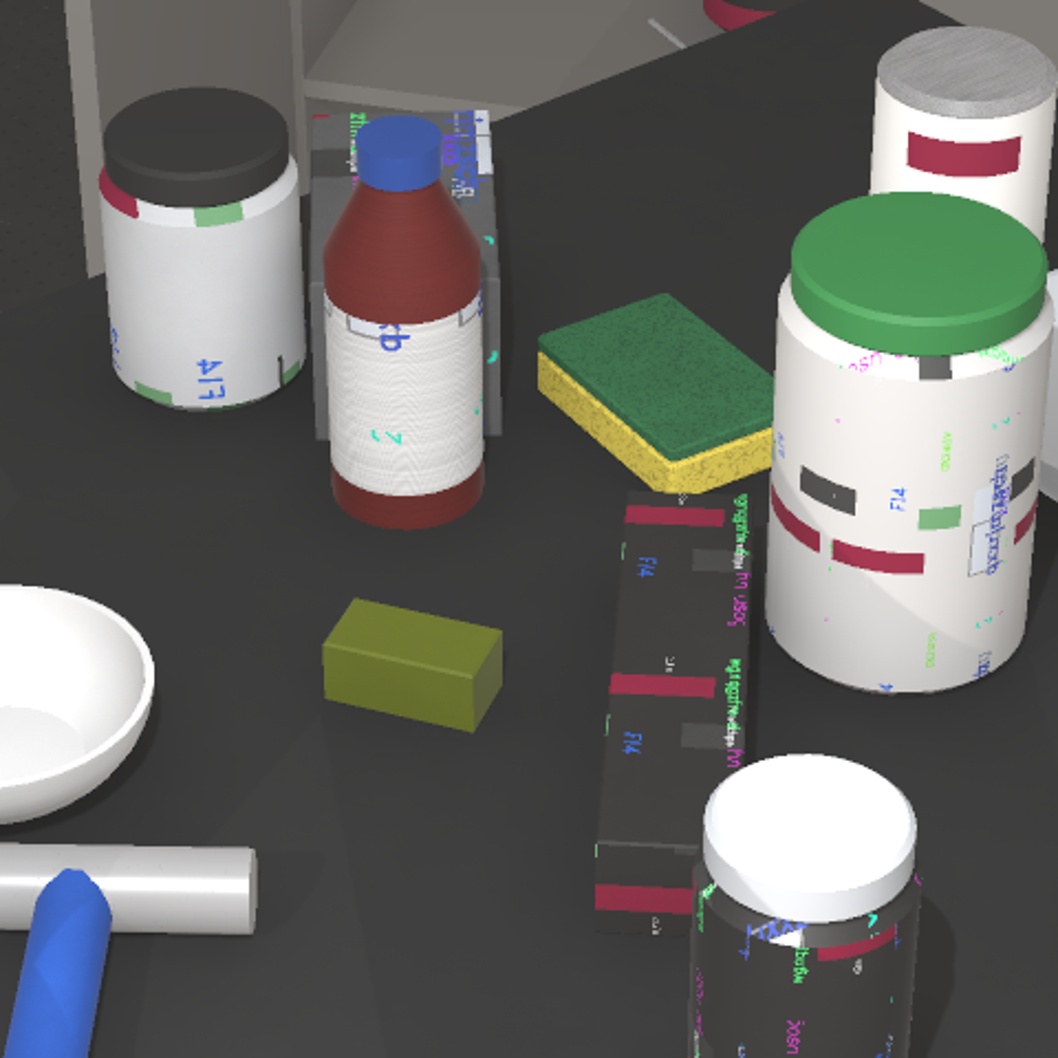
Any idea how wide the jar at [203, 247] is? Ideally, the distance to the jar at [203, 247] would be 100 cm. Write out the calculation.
Distance ≈ 136.6 cm
Edge pixels: (104, 253), (300, 244)
Size in pixels = √((300 − 104)² + (253 − 244)²) = 196 px
Focal length ≈ 3670 px
Real size = distance × size in pixels / focal length = 136.6 × 196 / 3670 = 7.3 cm
